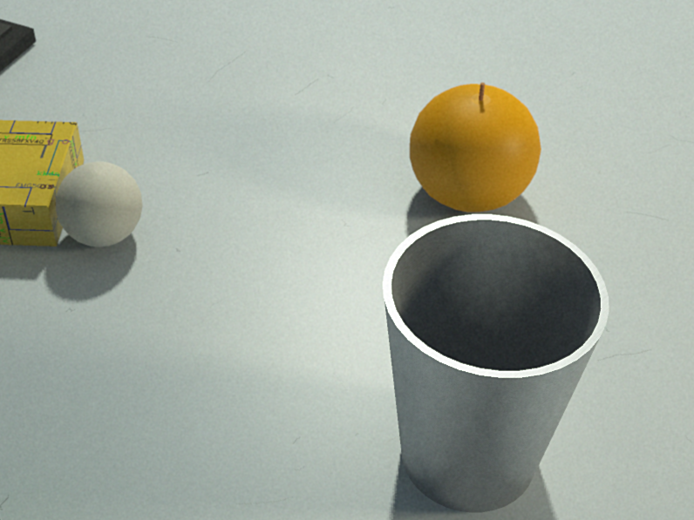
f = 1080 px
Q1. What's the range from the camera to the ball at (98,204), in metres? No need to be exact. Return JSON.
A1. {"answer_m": 0.55}

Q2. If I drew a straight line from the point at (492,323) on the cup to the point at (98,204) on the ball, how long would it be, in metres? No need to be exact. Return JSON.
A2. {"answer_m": 0.21}

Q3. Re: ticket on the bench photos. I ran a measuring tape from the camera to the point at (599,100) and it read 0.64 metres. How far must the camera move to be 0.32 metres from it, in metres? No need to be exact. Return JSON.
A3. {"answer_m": 0.32}

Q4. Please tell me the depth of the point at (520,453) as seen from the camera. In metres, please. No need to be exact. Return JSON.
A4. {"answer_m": 0.41}

